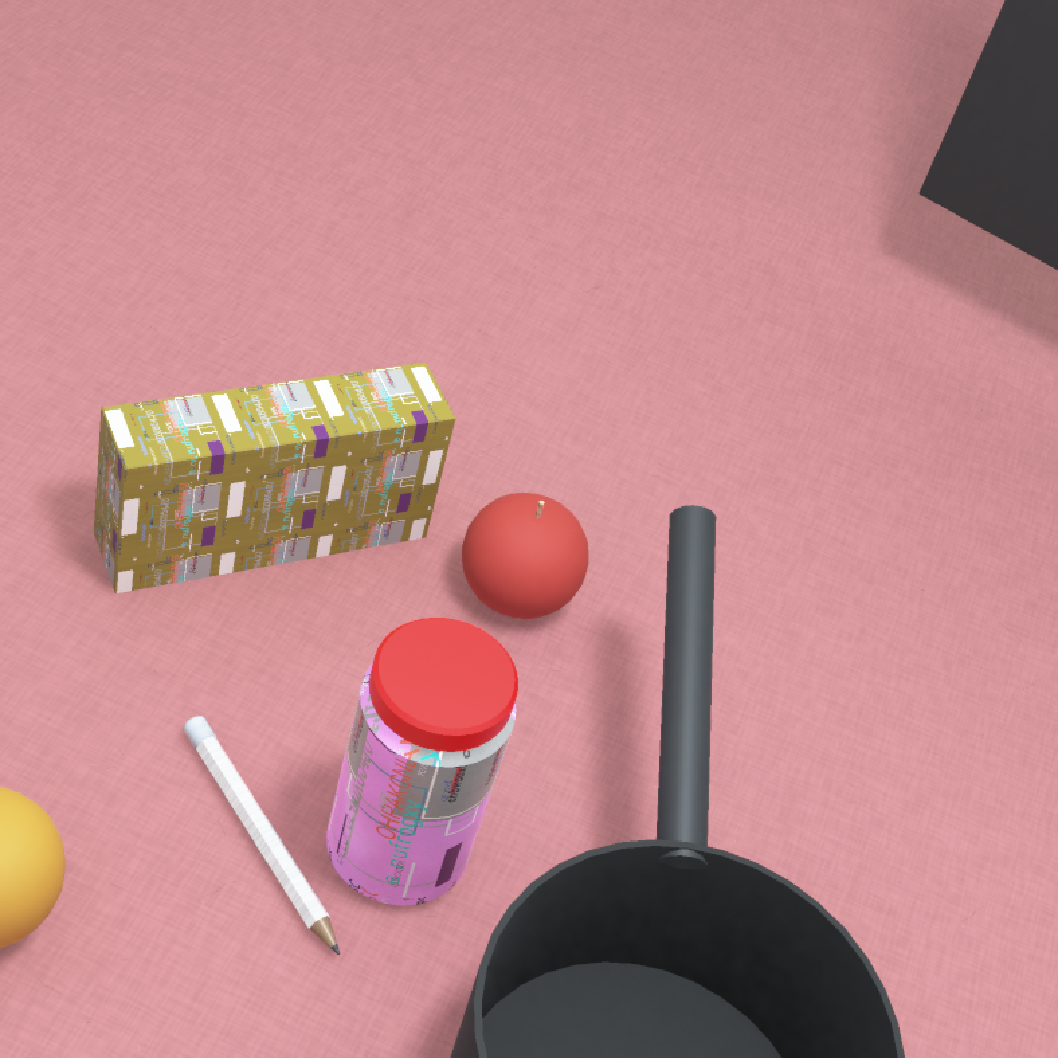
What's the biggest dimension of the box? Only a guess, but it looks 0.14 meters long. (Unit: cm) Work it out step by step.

Distance from the camera ~ 92.3 cm
Edge pixels: (95, 502), (446, 452)
Apparent size = sqrt((446 - 95)**2 + (502 - 452)**2) = 355 px
Focal length ~ 1900 px
Actual size = distance from the camera * apparent size / focal length = 92.3 * 355 / 1900 = 17.2 cm
